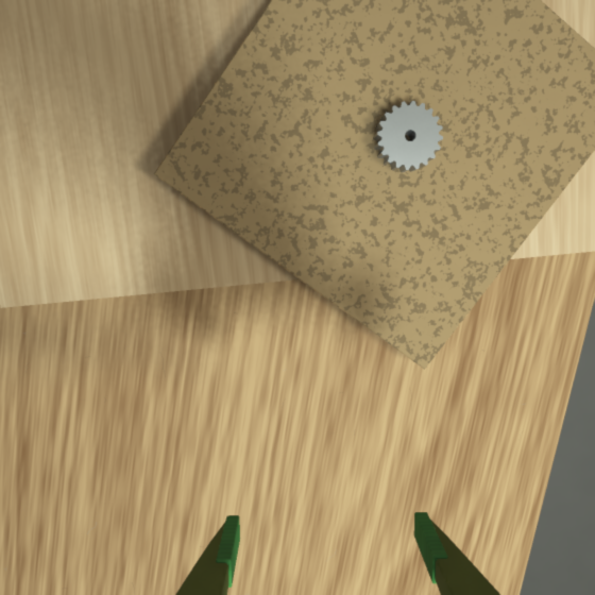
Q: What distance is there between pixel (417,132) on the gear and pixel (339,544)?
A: 28.3cm.
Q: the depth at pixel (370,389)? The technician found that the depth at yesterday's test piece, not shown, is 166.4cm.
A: 30.7cm.
